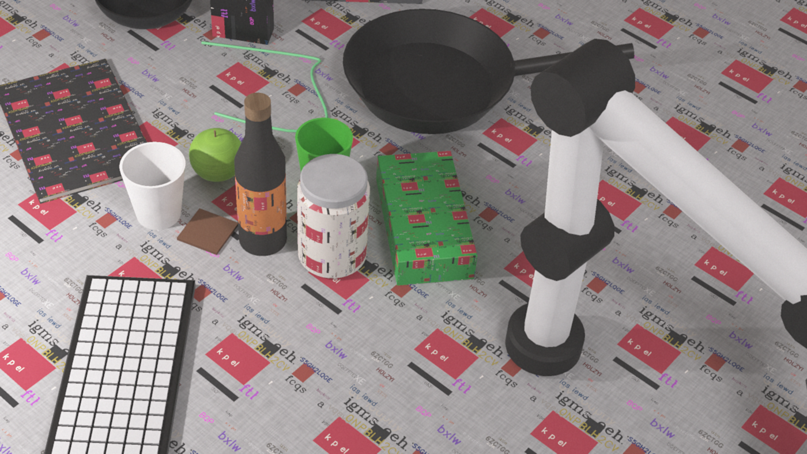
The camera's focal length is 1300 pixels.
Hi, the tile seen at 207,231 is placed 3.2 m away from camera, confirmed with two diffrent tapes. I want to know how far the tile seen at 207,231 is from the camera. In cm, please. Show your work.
Depth = 320.0 cm (from the question)
There's nothing to calculate: the depth is 320.0 cm.
